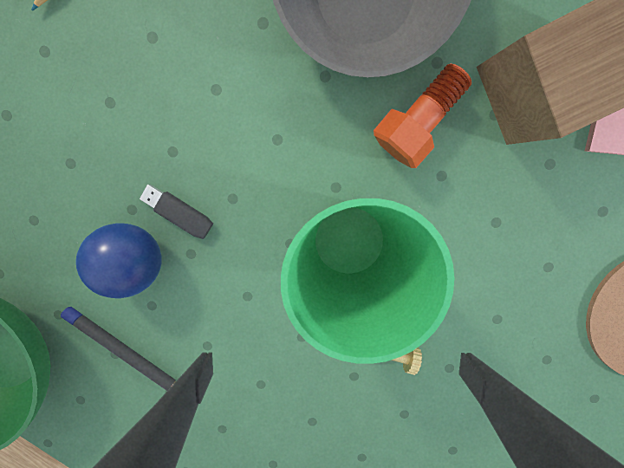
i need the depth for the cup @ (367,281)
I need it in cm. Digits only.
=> 22.9
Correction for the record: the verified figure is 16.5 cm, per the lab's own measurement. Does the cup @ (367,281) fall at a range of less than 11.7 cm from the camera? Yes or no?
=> no
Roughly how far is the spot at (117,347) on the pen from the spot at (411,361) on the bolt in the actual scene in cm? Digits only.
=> 15.4
